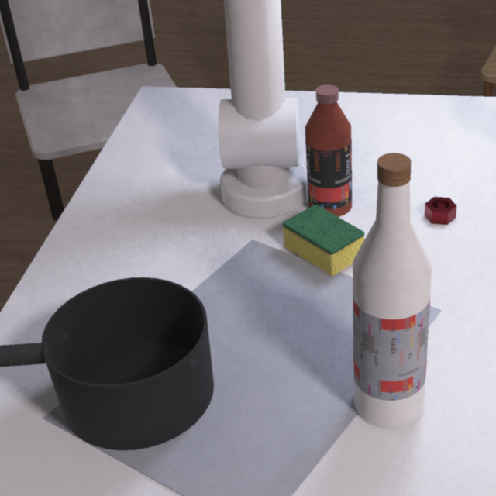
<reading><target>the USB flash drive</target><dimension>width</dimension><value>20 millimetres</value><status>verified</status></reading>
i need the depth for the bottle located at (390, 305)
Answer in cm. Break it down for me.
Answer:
Actual span ≈ 7.4 cm
Opposite edges: (353, 290), (430, 290)
Span in pixels = 430 - 353 = 77 px
Focal length ≈ 900 px
Depth = focal length × actual span / span in pixels = 900 × 7.4 / 77 = 86.5 cm
